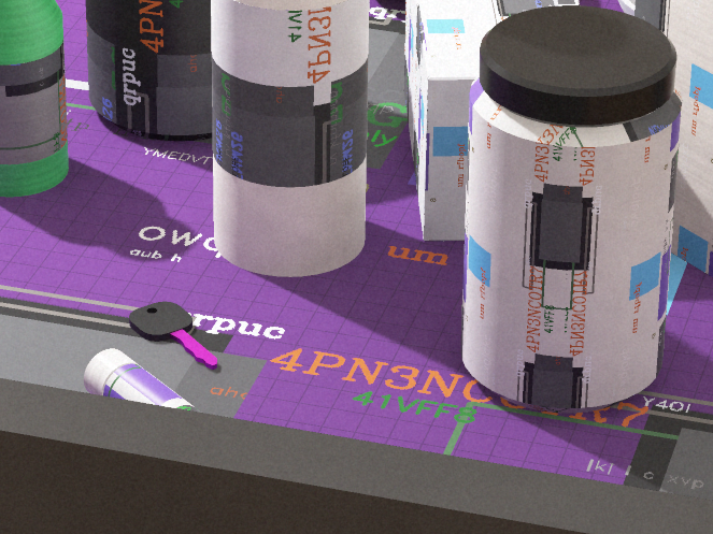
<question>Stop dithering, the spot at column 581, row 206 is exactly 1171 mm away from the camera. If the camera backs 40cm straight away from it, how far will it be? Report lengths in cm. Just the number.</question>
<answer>157.1</answer>
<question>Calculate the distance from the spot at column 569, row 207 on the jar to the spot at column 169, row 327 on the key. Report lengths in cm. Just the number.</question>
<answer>19.4</answer>
